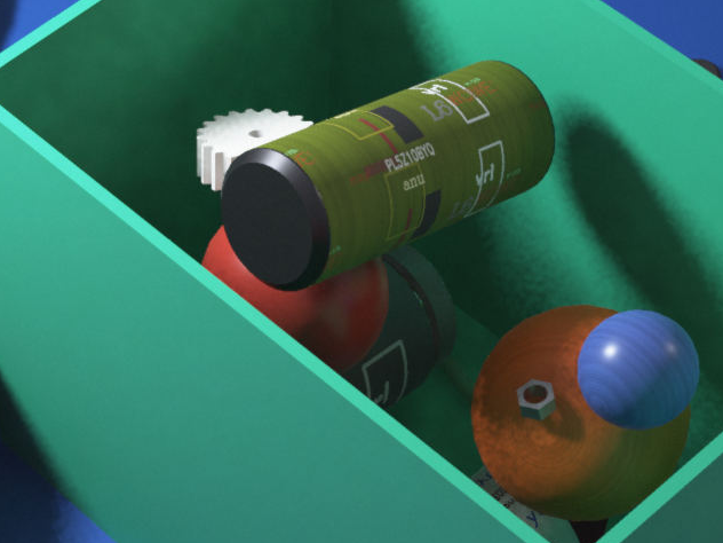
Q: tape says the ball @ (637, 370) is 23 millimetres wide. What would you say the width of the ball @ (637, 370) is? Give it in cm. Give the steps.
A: Physical size ≈ 2.3 cm (given)
So the width is 2.3 cm.
